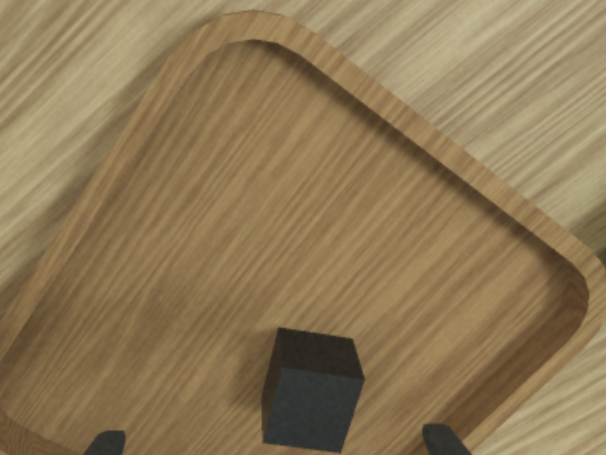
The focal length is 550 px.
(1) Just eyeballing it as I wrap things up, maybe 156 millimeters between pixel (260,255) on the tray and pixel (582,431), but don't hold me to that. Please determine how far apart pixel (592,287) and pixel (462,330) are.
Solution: 51 millimeters.
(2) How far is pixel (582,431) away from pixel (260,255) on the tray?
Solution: 177 millimeters.
